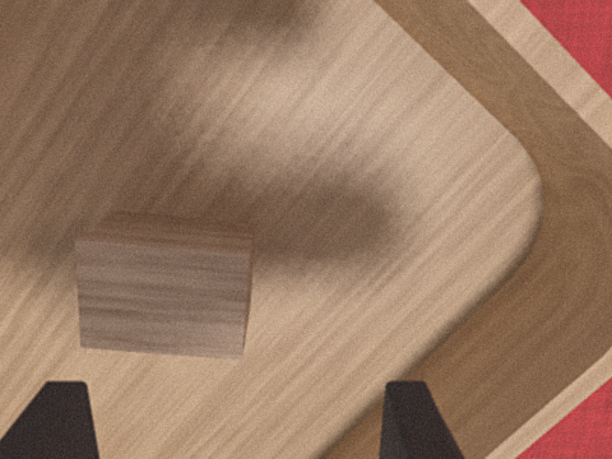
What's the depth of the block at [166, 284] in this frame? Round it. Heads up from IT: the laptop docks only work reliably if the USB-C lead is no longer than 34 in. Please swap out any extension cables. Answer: 6 in.
